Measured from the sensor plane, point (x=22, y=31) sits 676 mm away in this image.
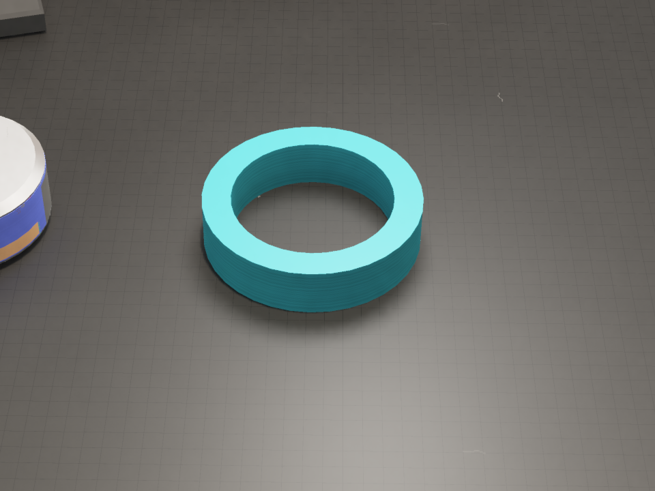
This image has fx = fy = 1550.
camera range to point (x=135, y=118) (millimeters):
638
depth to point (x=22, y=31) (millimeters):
676
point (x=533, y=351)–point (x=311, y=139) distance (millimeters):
123
